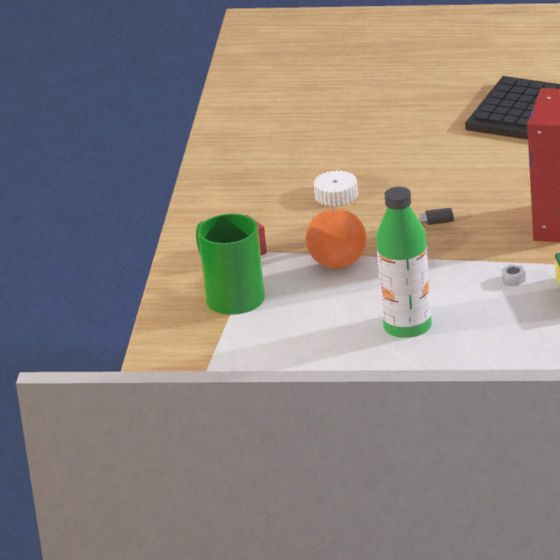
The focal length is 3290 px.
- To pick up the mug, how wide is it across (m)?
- 0.07 m.
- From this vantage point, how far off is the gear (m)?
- 4.07 m.
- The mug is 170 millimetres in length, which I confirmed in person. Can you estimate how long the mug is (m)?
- 0.17 m.
